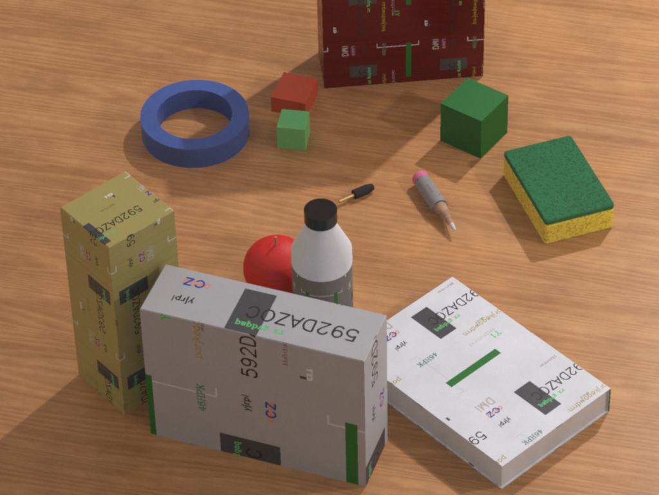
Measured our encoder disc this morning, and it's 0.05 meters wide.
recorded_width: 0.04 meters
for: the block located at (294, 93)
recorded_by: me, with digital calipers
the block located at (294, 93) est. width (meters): 0.04
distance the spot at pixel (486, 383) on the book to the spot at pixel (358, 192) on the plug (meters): 0.29
